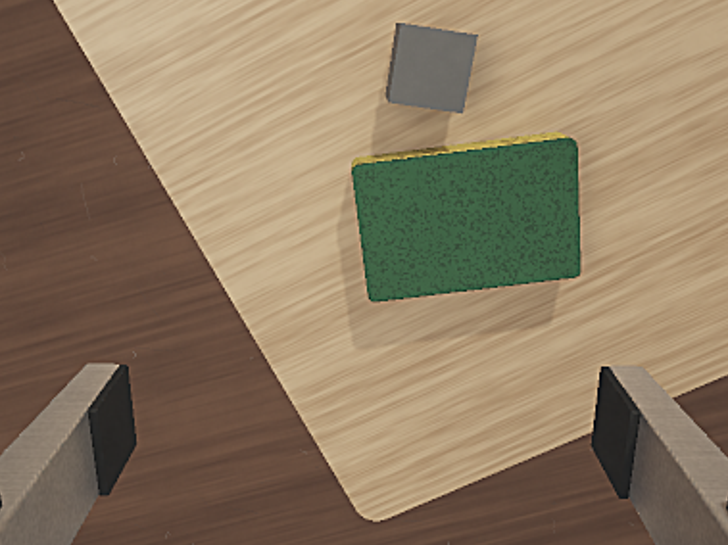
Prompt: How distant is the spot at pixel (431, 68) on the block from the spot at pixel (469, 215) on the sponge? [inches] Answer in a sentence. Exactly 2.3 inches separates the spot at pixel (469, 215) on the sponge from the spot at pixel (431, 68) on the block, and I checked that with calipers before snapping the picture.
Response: I get 2.3 inches.

